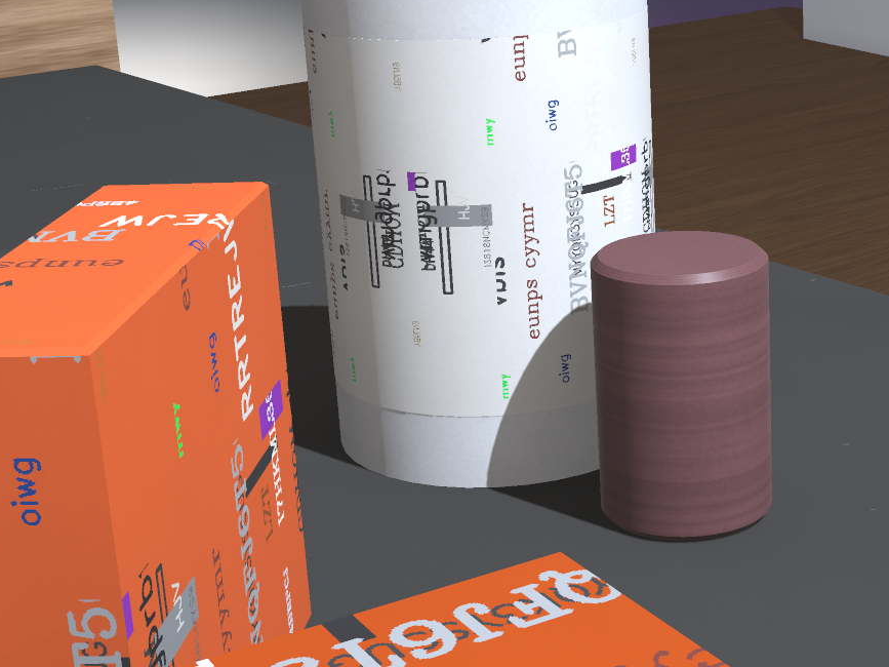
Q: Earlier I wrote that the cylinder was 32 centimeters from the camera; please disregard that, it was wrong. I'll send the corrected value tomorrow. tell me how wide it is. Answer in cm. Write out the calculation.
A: Distance ~ 32.3 cm
Edges: (596, 387), (769, 384)
Size in the image = sqrt((769 - 596)**2 + (387 - 384)**2) = 173 px
Focal length ~ 1780 px
Real size = distance * size in the image / focal length = 32.3 * 173 / 1780 = 3.1 cm
